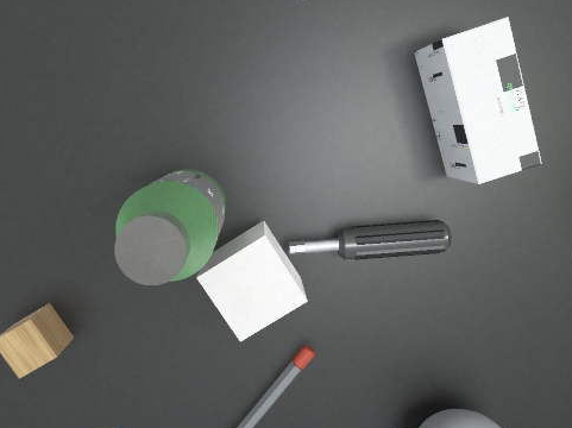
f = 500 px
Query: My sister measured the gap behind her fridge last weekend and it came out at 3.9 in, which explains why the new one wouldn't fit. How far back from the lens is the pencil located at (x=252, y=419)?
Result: Approximately 13.4 in.
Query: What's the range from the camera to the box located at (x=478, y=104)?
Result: Approximately 10.7 in.
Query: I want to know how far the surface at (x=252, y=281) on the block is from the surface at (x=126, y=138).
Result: Approximately 4.8 in.
